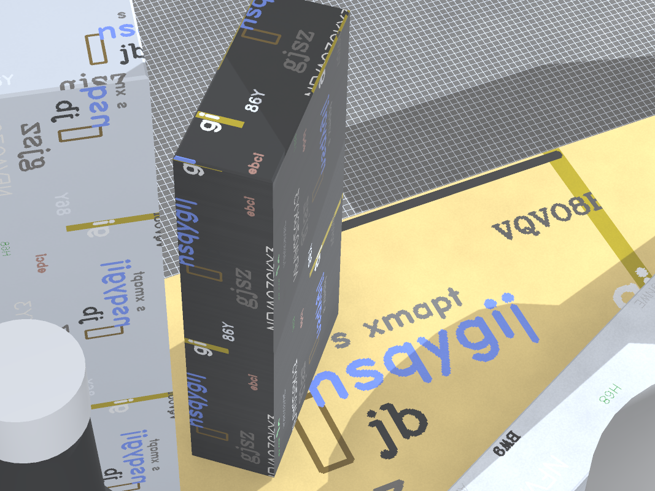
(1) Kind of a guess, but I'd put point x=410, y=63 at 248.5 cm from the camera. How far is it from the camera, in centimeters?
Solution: About 217.6 cm
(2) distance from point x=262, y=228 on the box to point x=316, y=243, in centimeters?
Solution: About 8.7 cm
